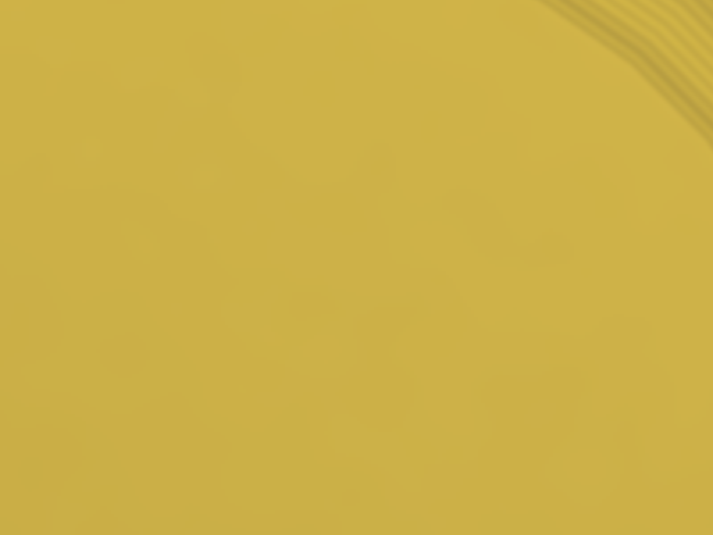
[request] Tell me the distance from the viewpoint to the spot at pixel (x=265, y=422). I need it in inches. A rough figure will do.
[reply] ~6 inches
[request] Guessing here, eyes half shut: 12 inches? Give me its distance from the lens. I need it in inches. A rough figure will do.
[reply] ~6 inches
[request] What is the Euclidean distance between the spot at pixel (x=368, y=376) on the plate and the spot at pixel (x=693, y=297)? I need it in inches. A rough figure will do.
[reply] ~1 inch
